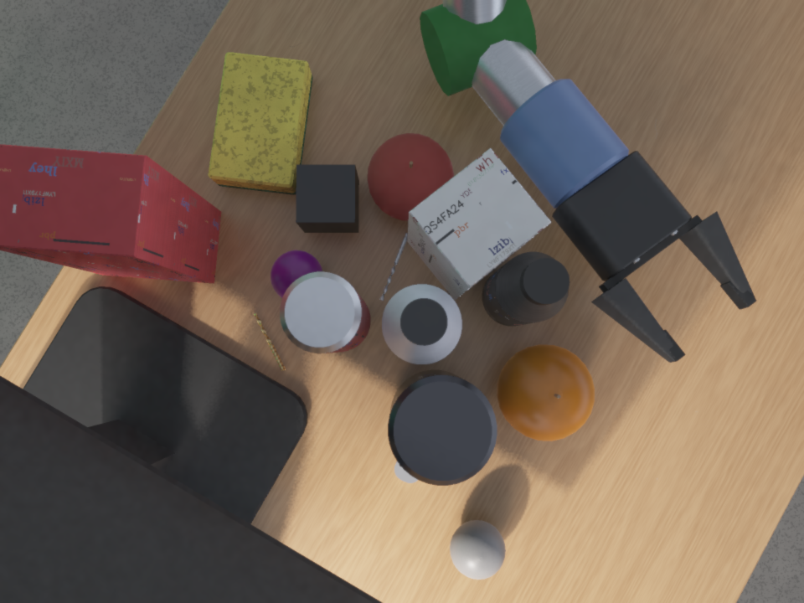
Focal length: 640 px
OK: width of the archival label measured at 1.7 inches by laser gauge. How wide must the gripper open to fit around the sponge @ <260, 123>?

2.9 inches or so.

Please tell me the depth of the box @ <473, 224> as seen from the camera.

Close to 16.8 inches.

